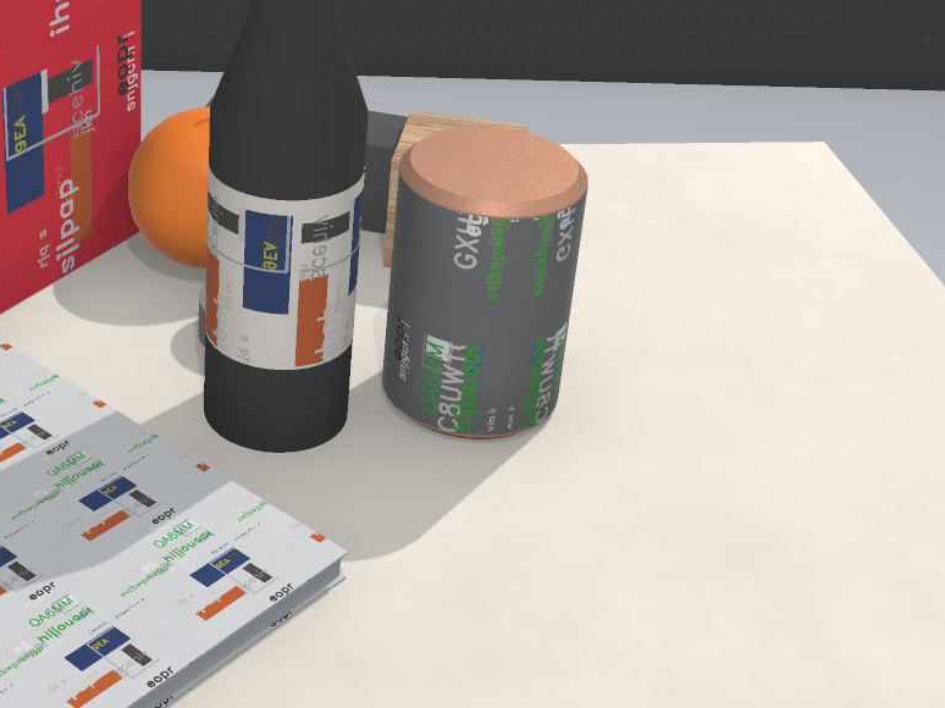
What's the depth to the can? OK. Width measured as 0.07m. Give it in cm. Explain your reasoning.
Actual span = 7.0 cm, as given
Edges: (391, 271), (571, 293)
Apparent span = sqrt((571 - 391)**2 + (293 - 271)**2) = 181 px
Focal length ~ 1730 px
Depth = focal length * actual span / apparent span = 1730 * 7.0 / 181 = 66.9 cm
